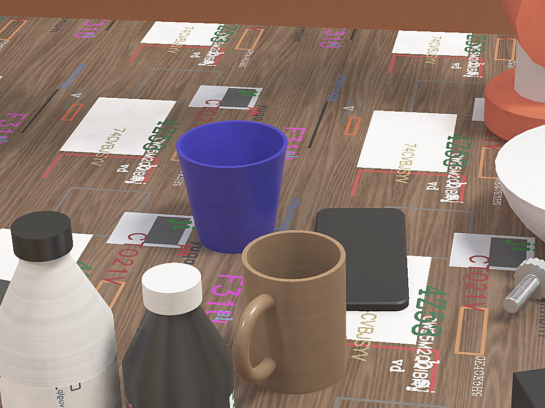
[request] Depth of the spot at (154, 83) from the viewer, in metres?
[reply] 1.361 meters
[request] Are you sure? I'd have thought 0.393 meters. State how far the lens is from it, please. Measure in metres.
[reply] 1.361 meters
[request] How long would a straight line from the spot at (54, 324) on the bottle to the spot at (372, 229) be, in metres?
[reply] 0.413 meters
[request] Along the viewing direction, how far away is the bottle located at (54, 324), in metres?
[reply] 0.701 meters
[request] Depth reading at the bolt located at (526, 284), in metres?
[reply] 0.968 meters
